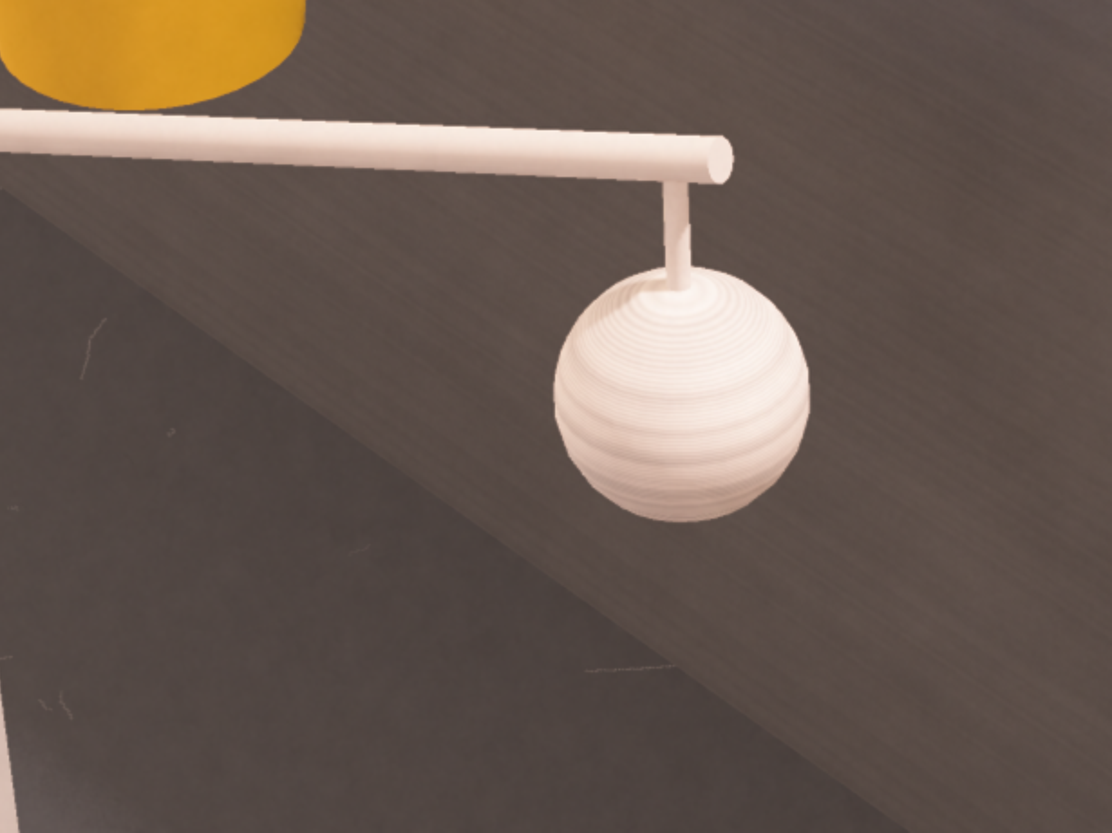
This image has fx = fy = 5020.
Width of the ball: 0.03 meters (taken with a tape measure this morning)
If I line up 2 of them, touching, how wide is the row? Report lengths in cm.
6
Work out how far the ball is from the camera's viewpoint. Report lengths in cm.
59.1
